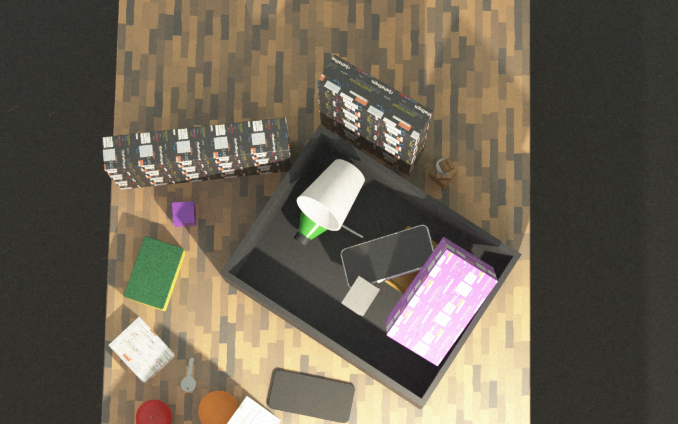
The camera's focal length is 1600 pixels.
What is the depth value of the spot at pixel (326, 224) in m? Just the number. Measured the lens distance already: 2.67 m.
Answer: 2.67
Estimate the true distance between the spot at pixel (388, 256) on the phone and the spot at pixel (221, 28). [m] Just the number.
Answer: 0.52
